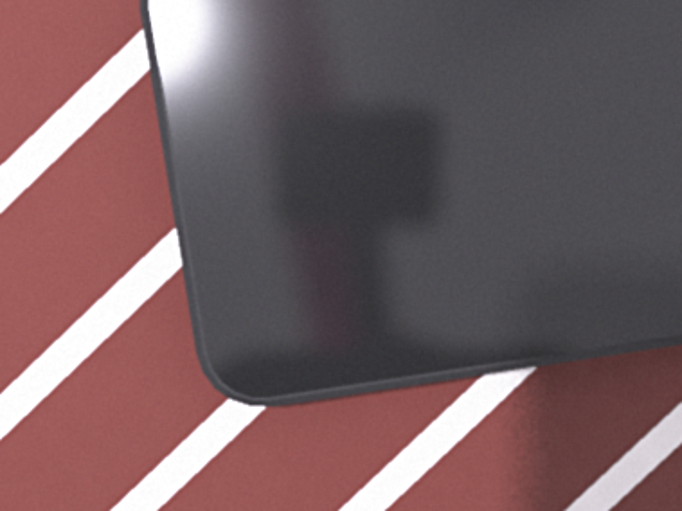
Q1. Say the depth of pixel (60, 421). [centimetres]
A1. Maybe 15 cm.

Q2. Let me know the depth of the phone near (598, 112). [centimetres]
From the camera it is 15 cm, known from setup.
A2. 15 cm.

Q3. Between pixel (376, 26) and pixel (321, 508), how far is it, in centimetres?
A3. 9 cm

